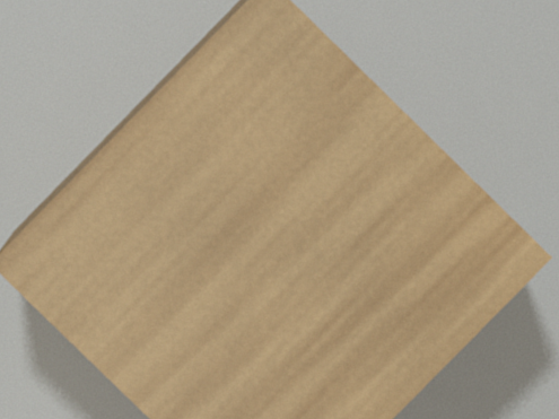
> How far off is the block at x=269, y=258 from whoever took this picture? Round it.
About 37 cm.
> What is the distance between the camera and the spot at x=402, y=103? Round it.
The camera is 42 cm from the spot at x=402, y=103.
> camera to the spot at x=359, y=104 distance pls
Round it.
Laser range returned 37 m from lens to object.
It looks closer to 37 cm, so I'd double-check that 37 m.
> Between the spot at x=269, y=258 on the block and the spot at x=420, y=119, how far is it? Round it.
About 6 cm, straight-line.
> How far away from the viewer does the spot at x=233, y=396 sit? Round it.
The spot at x=233, y=396 sits about 37 cm away.
